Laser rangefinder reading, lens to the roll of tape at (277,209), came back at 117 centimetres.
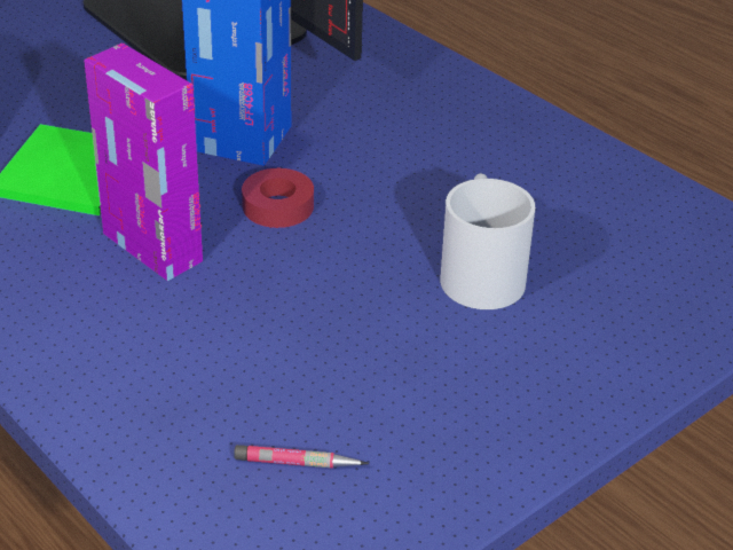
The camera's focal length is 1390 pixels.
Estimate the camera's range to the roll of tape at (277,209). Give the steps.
Distance from the camera = 117.0 cm (given)
So the depth is 117.0 cm.
